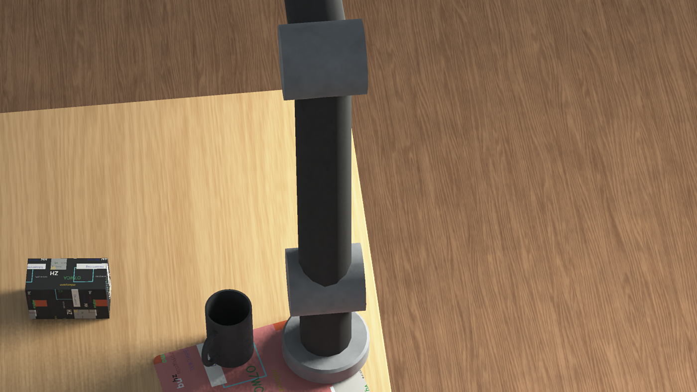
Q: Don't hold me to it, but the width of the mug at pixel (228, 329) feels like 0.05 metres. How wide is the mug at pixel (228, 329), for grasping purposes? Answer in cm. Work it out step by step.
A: Depth ≈ 362.2 cm
Edges: (206, 327), (252, 329)
Span in the image = sqrt((252 - 206)^2 + (329 - 327)^2) = 46 px
Focal length ≈ 2380 px
Real span = depth * span in the image / focal length = 362.2 * 46 / 2380 = 7.0 cm
